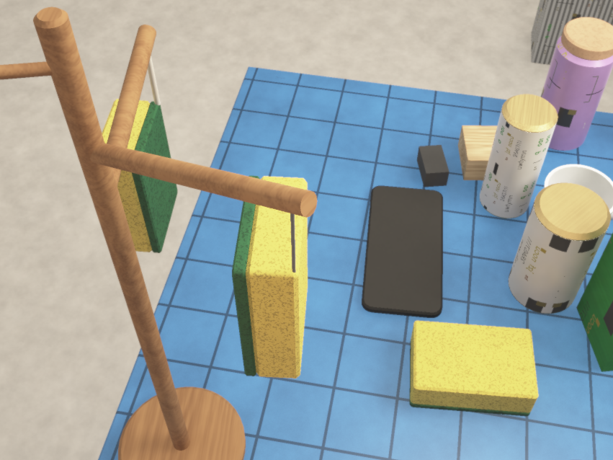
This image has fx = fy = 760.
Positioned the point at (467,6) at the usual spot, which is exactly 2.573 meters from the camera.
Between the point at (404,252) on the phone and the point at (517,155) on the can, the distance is 0.147 meters.
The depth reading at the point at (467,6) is 2.573 meters.
